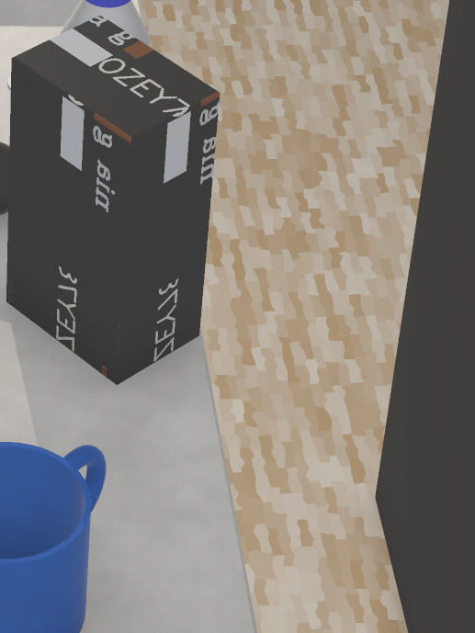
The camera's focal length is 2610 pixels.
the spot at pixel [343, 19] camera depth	3.4m
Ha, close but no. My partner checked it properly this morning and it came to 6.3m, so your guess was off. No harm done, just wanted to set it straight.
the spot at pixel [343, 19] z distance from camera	6.3m
